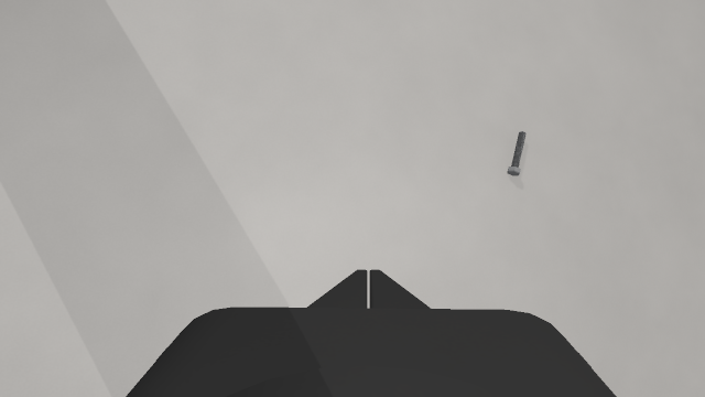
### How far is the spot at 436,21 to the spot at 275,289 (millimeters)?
Approx. 170 millimetres

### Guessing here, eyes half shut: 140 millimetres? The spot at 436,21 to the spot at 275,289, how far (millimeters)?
Approx. 170 millimetres

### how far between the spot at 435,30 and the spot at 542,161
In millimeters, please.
Approx. 97 millimetres

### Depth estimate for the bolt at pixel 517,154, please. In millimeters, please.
Approx. 211 millimetres

